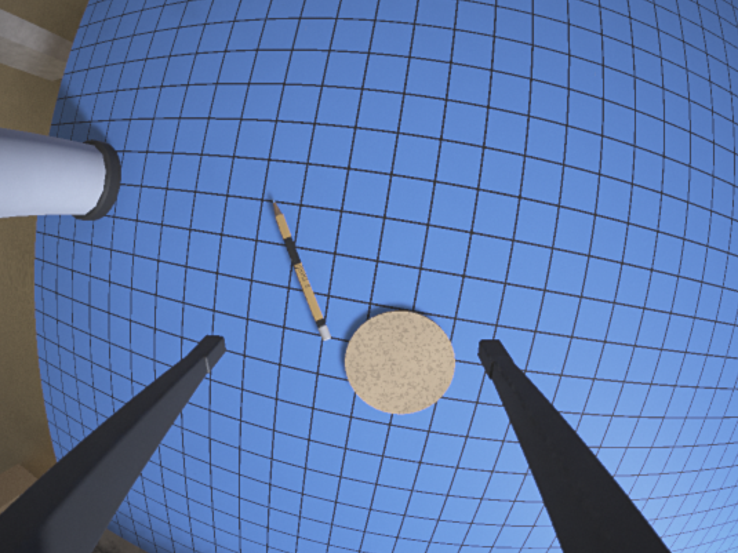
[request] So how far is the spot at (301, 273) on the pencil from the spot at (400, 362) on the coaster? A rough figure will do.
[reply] 11 cm
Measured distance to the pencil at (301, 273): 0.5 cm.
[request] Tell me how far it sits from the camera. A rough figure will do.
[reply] I think there's been a mix-up: it looks like 31 cm, not 0.5 cm.
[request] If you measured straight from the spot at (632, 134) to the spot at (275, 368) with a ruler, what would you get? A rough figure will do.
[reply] 39 cm
